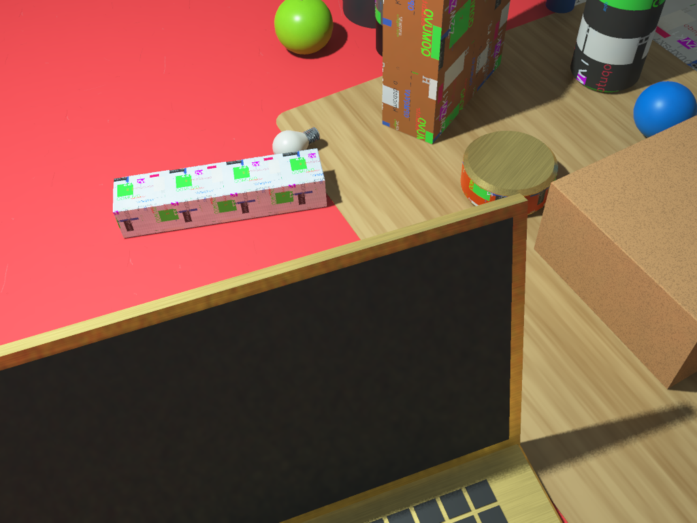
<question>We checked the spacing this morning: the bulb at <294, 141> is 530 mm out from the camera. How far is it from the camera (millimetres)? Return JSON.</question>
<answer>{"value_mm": 530}</answer>
